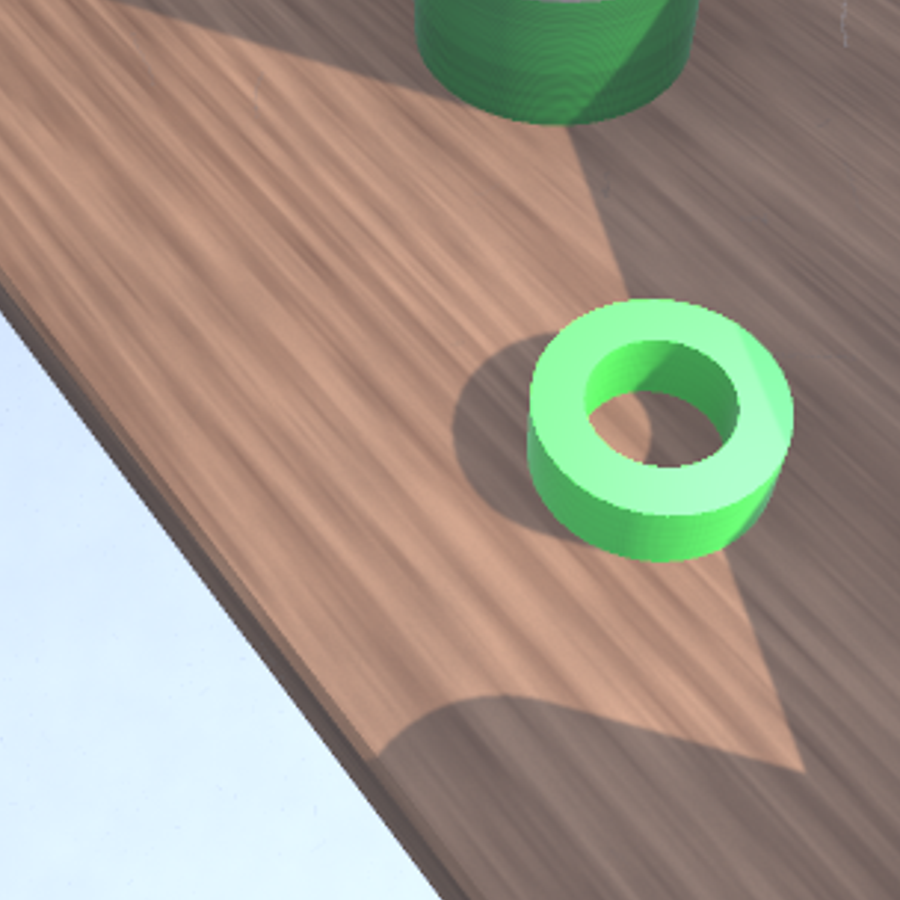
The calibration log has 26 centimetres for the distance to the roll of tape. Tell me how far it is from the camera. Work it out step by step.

Distance ≈ 26.0 cm (your figure)
There's nothing to calculate: the depth is 26.0 cm.
